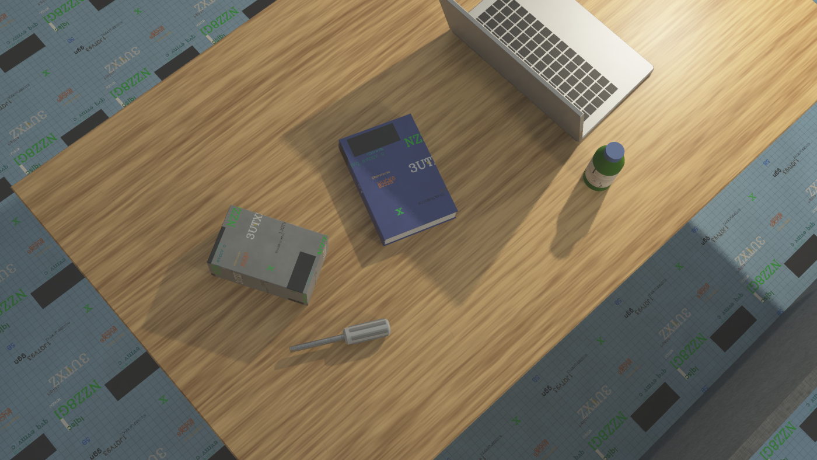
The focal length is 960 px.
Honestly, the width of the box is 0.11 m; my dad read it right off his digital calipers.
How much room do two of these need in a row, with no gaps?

0.22 m

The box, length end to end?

0.16 m

